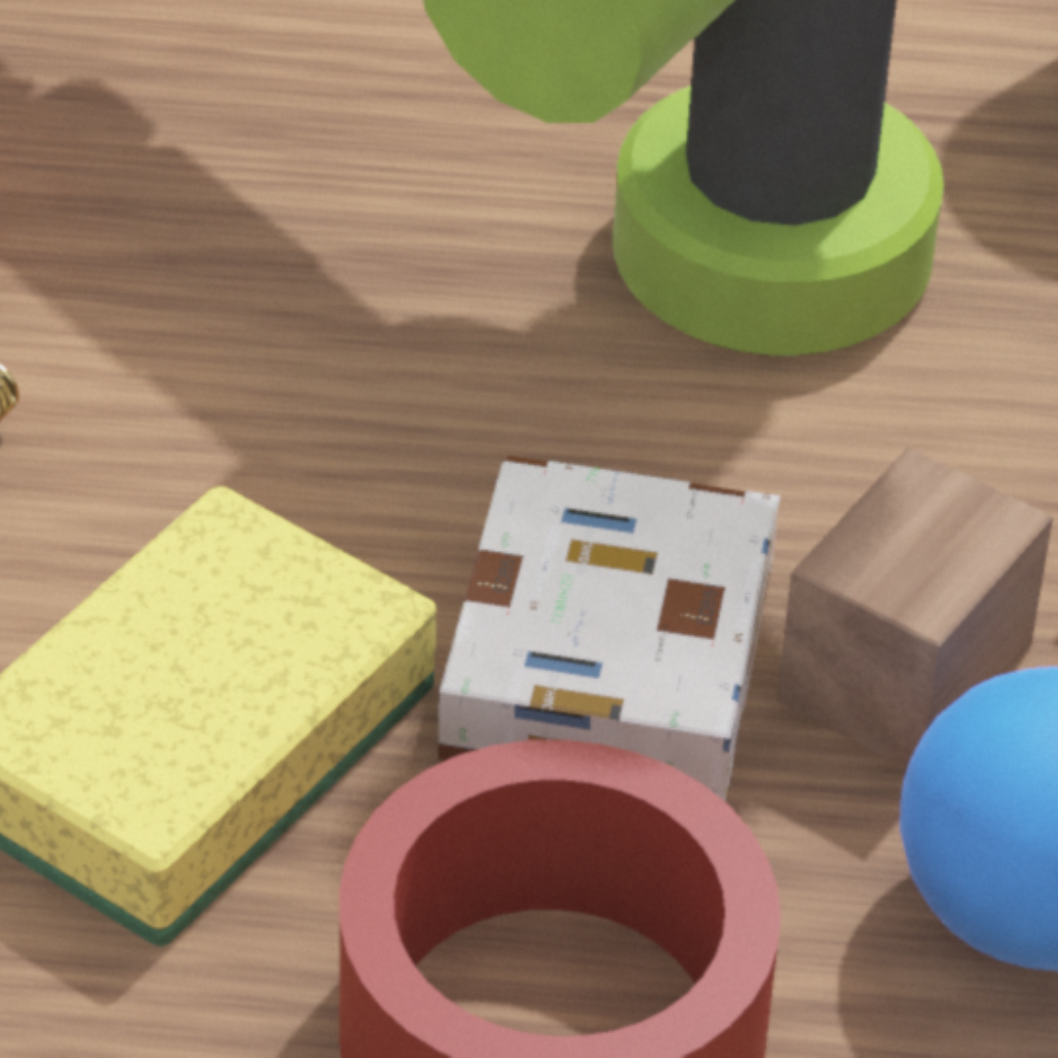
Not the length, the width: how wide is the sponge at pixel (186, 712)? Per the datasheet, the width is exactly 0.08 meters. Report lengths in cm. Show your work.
Physical size = 8.0 cm, as given
Answer: 8.0 cm
